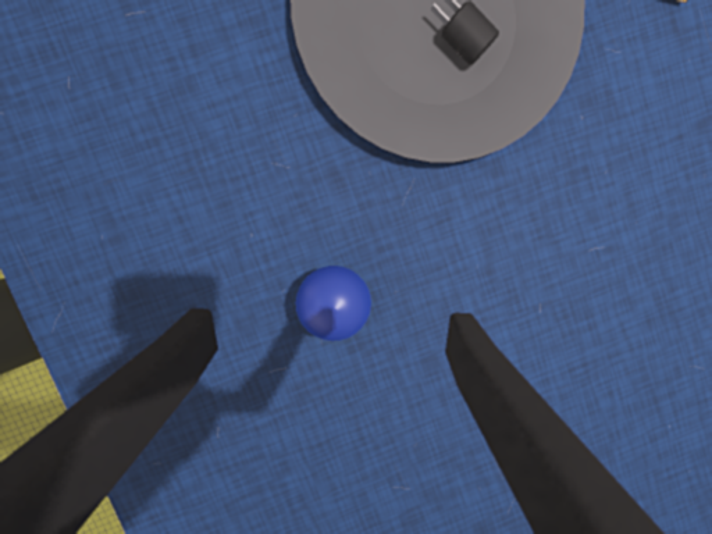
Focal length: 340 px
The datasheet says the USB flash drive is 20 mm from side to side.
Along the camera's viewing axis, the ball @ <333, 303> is 232 mm out.
